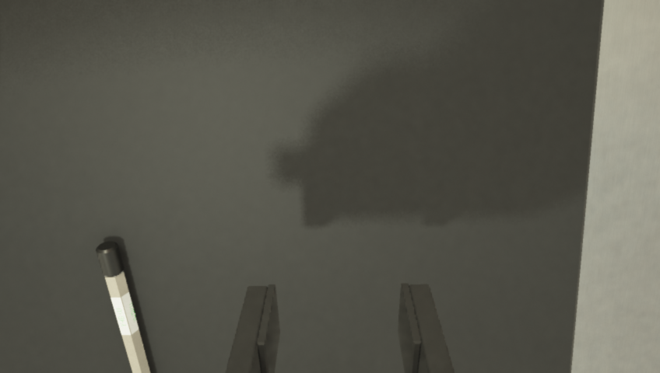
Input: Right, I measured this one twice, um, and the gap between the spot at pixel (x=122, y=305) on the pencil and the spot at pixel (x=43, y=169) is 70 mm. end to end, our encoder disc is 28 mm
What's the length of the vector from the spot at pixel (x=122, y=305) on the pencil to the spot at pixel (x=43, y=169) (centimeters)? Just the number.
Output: 7
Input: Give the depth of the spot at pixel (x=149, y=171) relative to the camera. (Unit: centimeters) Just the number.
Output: 18.1
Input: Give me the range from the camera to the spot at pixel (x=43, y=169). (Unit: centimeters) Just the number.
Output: 18.1
